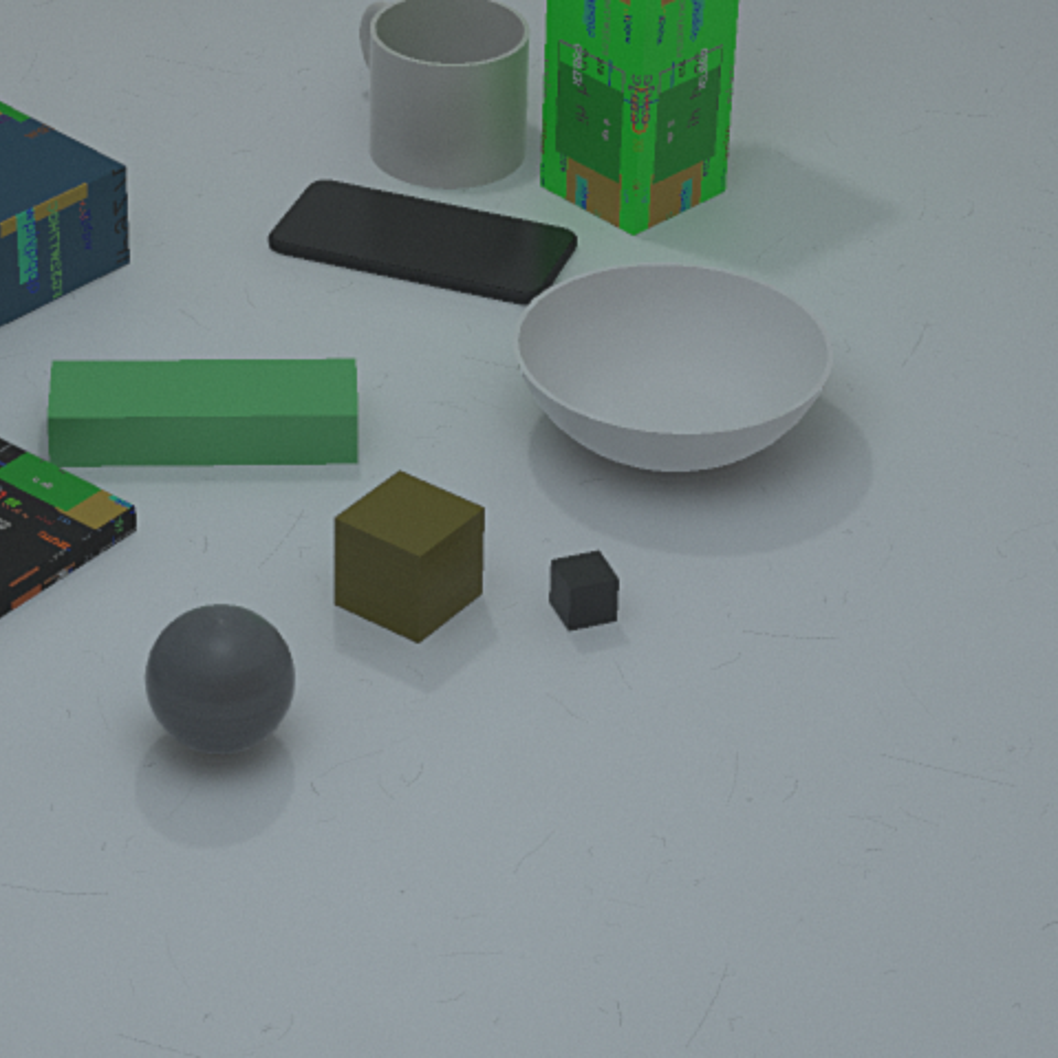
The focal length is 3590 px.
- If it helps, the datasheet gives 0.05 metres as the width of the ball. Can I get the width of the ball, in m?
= 0.05
